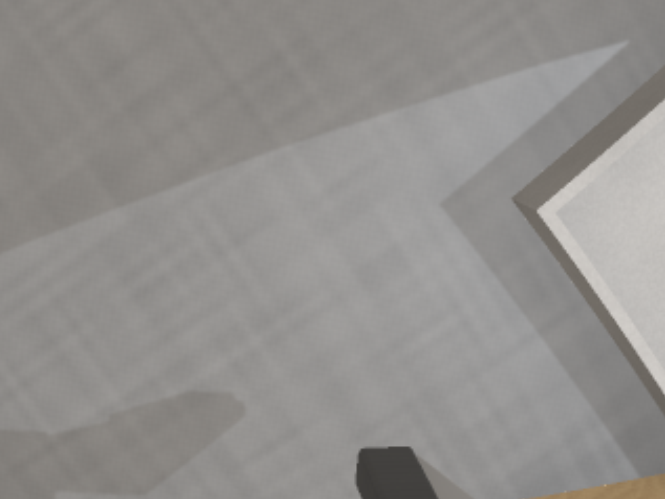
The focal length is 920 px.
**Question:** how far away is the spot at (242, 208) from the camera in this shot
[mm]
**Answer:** Close to 171mm.

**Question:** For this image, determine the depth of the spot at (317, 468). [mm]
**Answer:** Somewhere near 181mm.

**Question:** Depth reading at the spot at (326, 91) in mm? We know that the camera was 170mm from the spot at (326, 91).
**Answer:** No need to estimate: it's 170mm.

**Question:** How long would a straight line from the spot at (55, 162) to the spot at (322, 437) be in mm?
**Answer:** 75mm

